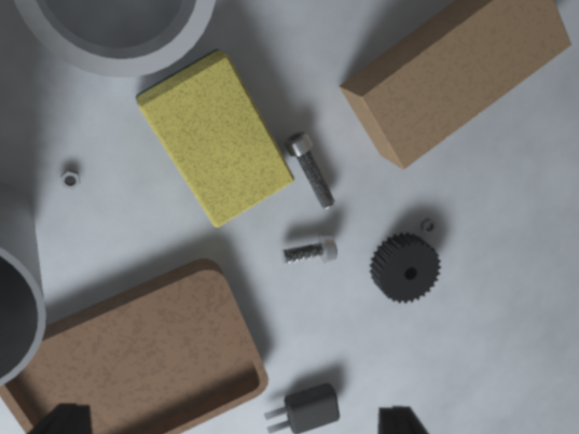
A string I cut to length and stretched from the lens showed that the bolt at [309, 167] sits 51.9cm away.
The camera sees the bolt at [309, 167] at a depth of 51.9cm.
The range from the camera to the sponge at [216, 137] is 46.8cm.
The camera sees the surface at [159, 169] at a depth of 50cm.
